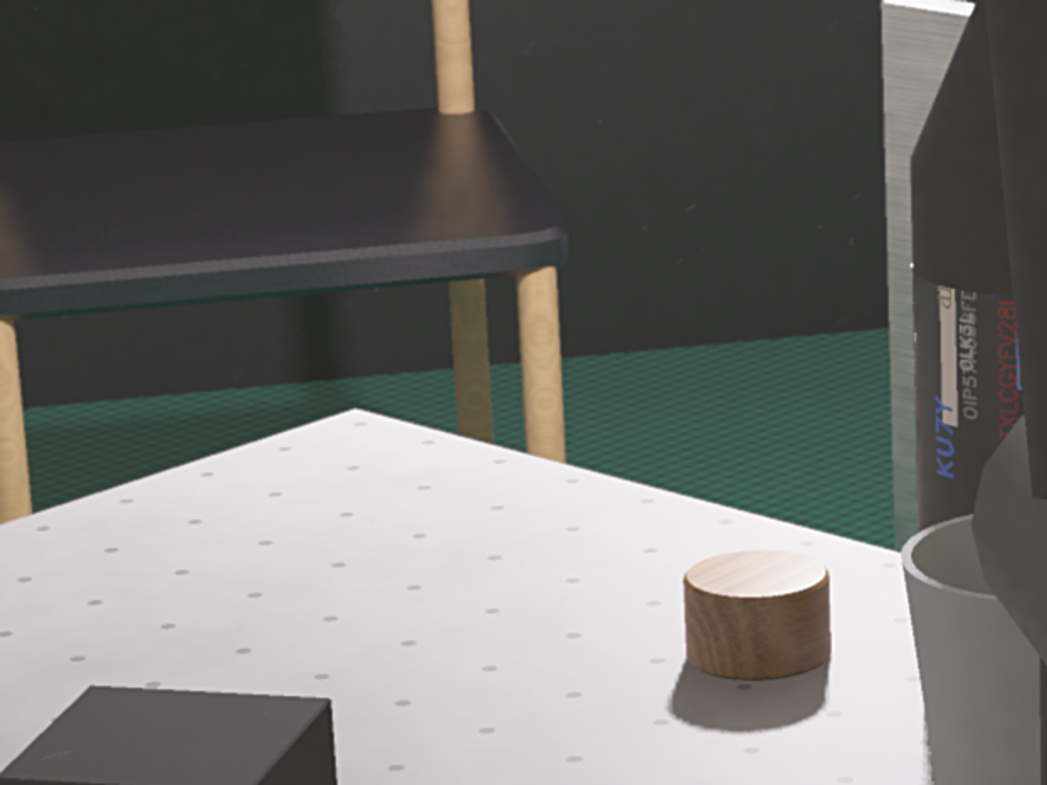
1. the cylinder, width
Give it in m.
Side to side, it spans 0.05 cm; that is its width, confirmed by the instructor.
Roughly 0.05 metres. The 0.05 cm figure must have the wrong number or unit.
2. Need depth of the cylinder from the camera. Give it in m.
1.43 metres
